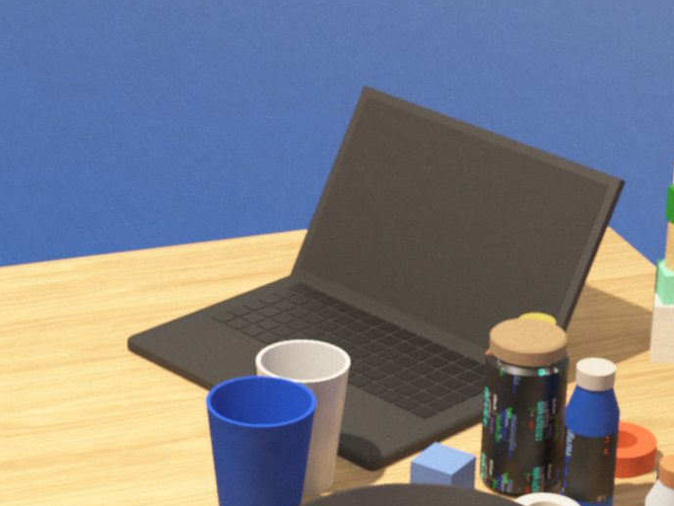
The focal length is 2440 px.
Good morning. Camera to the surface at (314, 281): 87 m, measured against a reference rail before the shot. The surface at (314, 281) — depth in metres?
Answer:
87 m can't be right. It looks like about 2.25 m.
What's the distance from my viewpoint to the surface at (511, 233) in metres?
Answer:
That's 2.13 m.
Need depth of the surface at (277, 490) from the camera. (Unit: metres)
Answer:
Roughly 1.81 m from the viewpoint.
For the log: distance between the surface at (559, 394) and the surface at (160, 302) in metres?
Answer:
I get 0.49 m.
